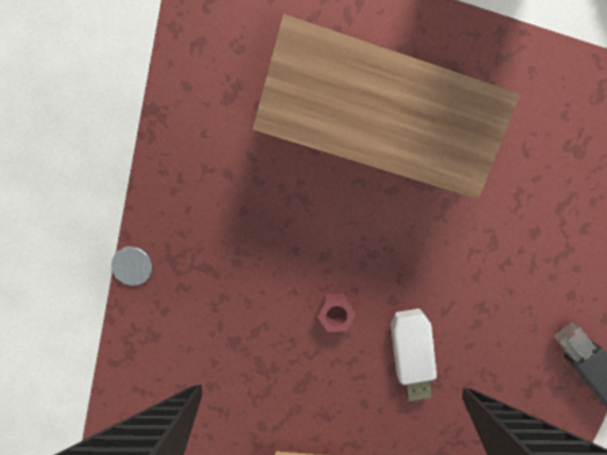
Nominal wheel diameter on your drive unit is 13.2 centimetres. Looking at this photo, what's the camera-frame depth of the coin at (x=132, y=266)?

20.4 centimetres

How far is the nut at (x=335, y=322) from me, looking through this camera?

21 centimetres

